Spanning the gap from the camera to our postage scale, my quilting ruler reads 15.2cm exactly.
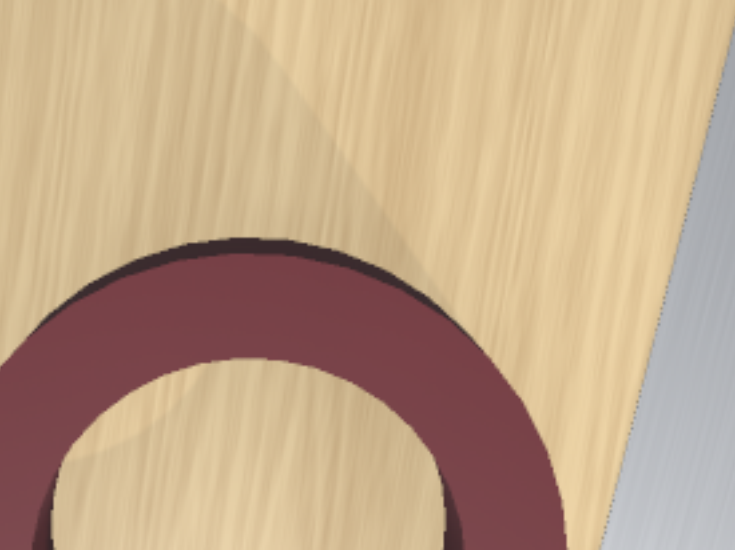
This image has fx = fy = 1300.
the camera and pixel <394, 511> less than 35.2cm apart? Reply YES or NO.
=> YES
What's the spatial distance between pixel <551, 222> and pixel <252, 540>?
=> They're about 8.4cm apart.
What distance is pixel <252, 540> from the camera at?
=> It's roughly 25.1cm from the lens.
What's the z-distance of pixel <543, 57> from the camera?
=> 24.3cm.
